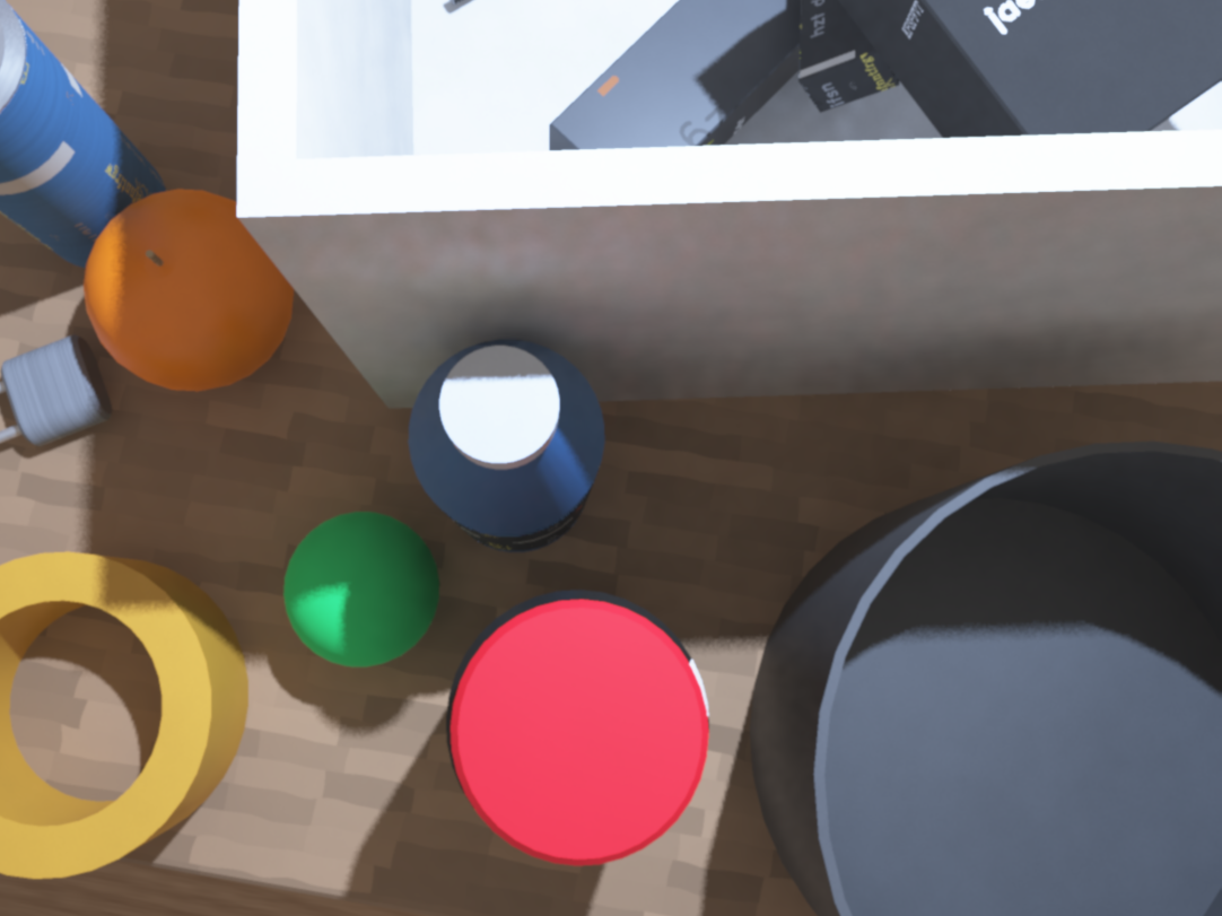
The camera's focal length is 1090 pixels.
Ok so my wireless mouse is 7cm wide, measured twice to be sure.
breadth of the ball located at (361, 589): 5cm
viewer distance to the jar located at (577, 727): 28cm
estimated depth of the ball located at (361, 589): 38cm
